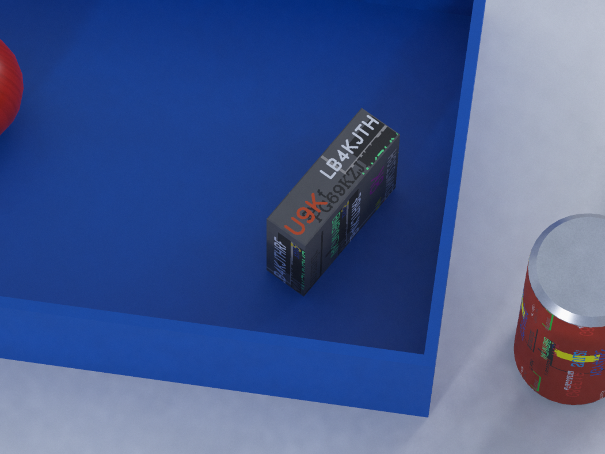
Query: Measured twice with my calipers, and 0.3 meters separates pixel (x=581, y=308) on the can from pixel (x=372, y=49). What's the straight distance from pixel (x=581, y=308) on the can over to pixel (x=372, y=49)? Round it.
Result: 0.3 meters
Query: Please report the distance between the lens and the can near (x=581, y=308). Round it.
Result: around 2 meters
